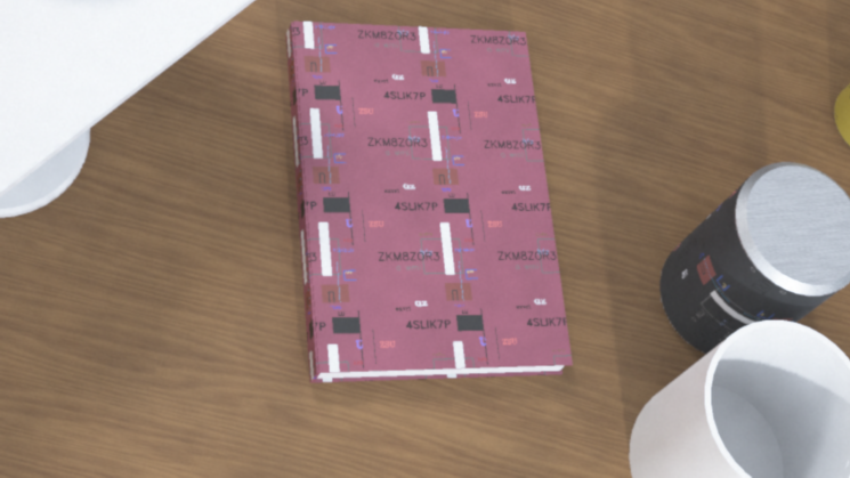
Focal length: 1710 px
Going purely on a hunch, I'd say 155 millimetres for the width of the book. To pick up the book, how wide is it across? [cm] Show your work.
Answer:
Depth ≈ 91.7 cm
Endpoints: (298, 207), (546, 189)
Apparent size = √((546 - 298)² + (207 - 189)²) = 249 px
Actual size = depth · apparent size / focal length = 91.7 · 249 / 1710 = 13.4 cm
